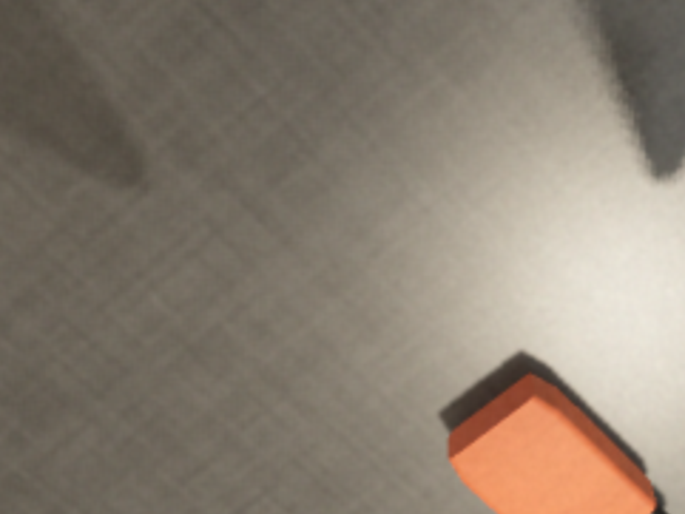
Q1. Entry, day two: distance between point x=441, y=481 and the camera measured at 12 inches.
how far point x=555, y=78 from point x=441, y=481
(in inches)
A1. 5

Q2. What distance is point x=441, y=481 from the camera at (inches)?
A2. 12

